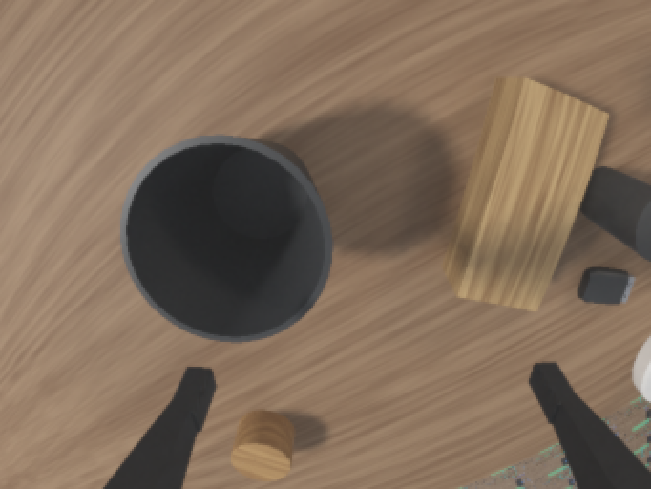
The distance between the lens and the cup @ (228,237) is 22.8 cm.
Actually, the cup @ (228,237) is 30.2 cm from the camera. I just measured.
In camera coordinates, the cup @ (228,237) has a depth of 30.2 cm.
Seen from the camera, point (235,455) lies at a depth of 35.3 cm.
